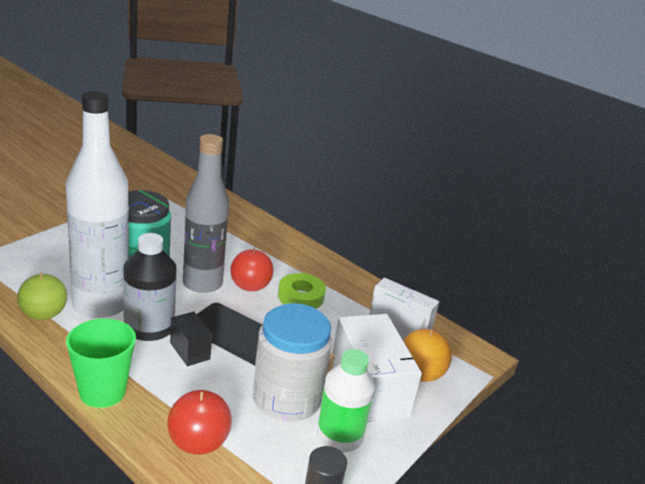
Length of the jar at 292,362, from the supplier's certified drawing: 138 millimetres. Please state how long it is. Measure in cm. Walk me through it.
Physical size: about 13.8 cm, as given
No estimate is needed, so the answer is 13.8 cm.
